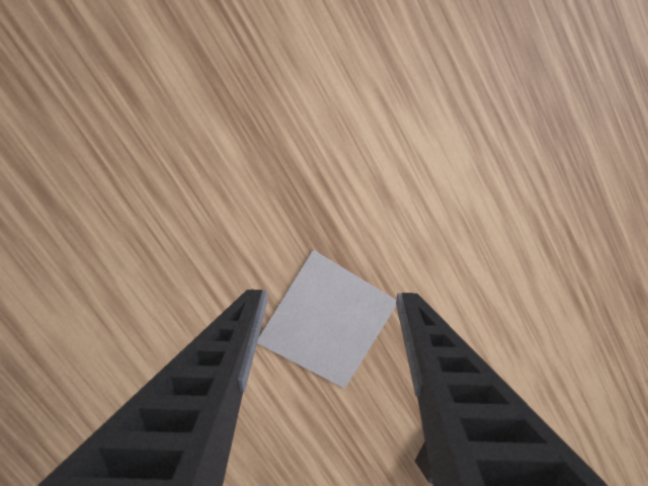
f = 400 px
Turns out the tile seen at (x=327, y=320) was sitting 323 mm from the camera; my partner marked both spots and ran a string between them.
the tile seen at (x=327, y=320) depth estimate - 323 mm
